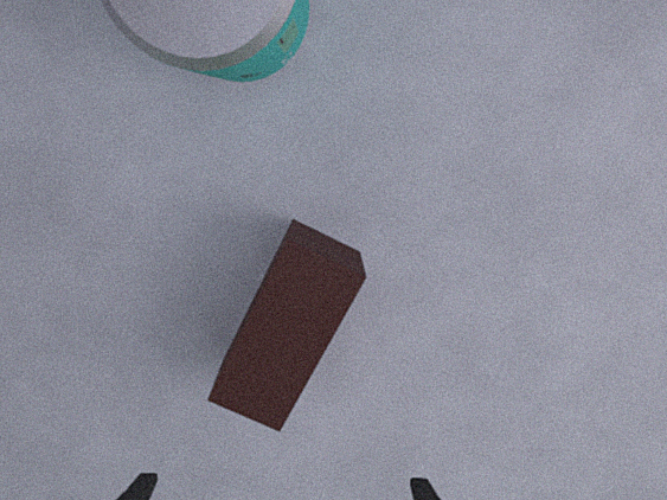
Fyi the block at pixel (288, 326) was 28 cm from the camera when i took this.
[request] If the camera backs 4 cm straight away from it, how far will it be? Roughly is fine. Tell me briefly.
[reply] Going by the figure you gave, it's 32 cm.
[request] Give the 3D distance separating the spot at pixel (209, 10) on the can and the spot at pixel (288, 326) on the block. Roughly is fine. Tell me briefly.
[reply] Straight line: 16 cm.
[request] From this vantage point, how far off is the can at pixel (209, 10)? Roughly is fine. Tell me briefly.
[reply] The depth is 18 cm.
